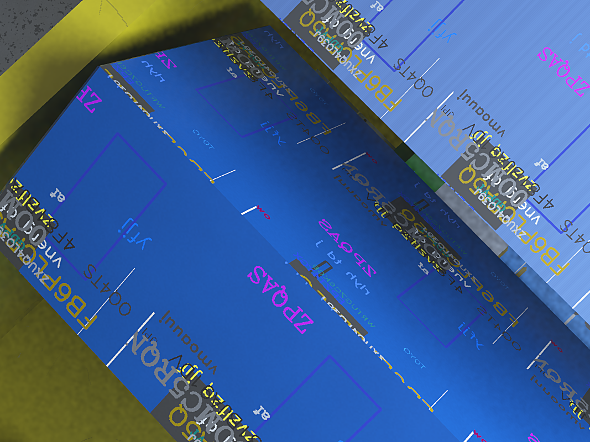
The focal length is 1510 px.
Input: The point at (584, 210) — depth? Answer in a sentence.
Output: I'd say 34 cm.
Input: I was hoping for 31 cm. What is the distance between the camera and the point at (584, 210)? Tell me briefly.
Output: 34 cm from the camera.
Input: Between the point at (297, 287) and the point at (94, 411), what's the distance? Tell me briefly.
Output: Somewhere around 26 cm.
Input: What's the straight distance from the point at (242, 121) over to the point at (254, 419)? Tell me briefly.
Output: approx 8 cm
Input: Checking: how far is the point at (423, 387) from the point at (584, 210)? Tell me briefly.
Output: Looks like 6 cm.
